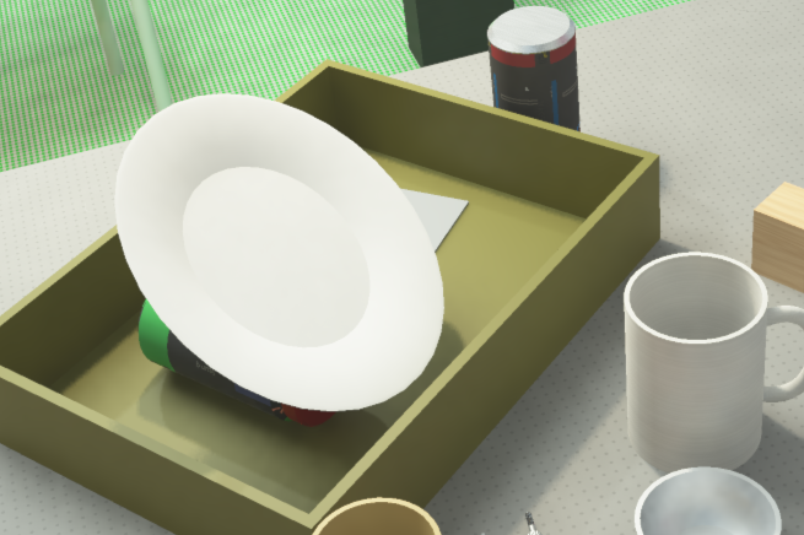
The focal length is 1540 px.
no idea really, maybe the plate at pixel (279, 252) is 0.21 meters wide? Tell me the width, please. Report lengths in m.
roughly 0.235 meters
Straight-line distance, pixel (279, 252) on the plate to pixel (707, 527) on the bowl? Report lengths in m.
roughly 0.319 meters
